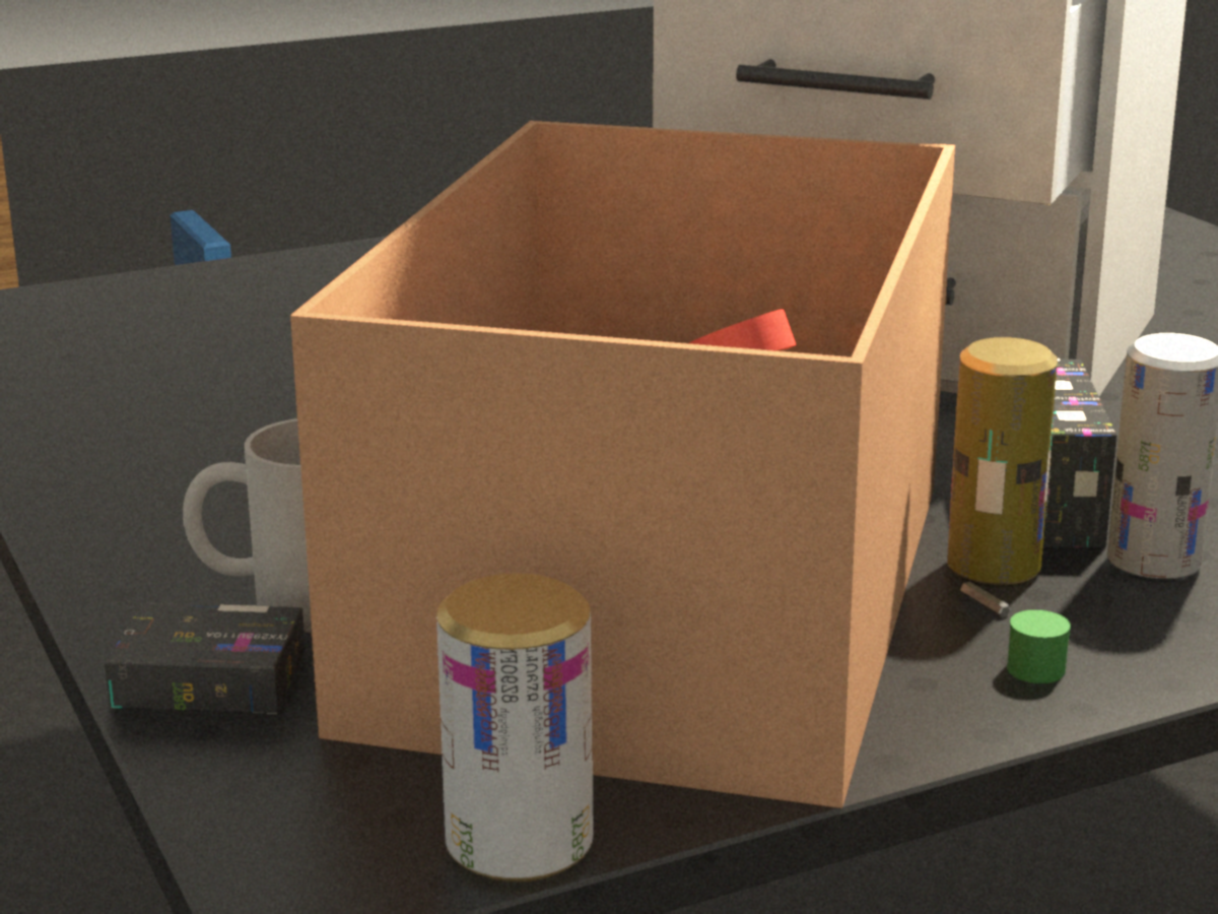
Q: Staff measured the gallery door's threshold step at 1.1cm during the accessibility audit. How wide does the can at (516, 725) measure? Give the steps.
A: Depth ≈ 89.5 cm
Edge pixels: (441, 728), (591, 726)
Apparent span = sqrt((591 - 441)^2 + (728 - 726)^2) = 150 px
Focal length ≈ 2070 px
Actual span = depth * apparent span / focal length = 89.5 * 150 / 2070 = 6.5 cm
